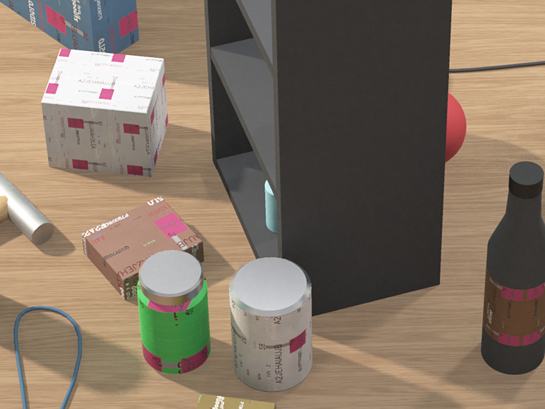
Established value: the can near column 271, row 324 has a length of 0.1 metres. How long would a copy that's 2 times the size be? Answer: That comes to 0.2 metres.
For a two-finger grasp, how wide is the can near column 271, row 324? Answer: 0.06 metres wide.
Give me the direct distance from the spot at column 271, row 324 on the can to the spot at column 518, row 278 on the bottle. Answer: 0.18 metres
